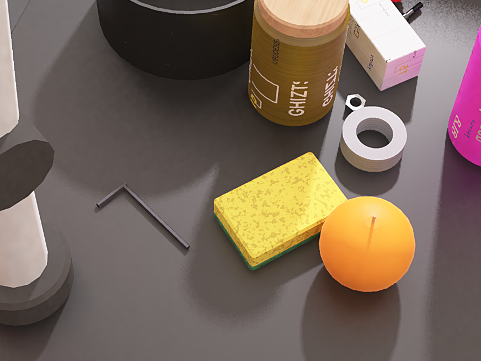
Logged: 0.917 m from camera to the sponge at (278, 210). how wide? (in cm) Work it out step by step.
Distance from the camera ≈ 91.7 cm (given)
Opposite edges: (263, 175), (300, 245)
Span in pixels = sqrt((300 - 263)^2 + (245 - 175)^2) = 79 px
Focal length ≈ 1130 px
Actual span = distance from the camera * span in pixels / focal length = 91.7 * 79 / 1130 = 6.4 cm
